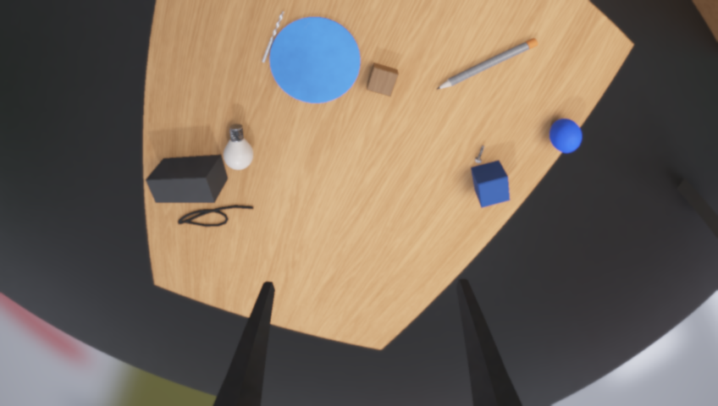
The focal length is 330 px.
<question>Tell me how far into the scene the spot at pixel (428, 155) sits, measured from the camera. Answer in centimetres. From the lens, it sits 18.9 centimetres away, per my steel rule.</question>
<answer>18.9 centimeters</answer>
